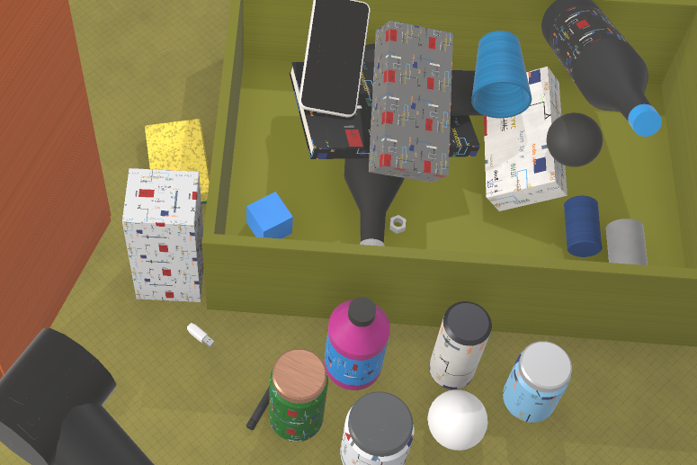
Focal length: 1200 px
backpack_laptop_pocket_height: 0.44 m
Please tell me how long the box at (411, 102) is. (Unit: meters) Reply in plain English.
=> around 0.19 m
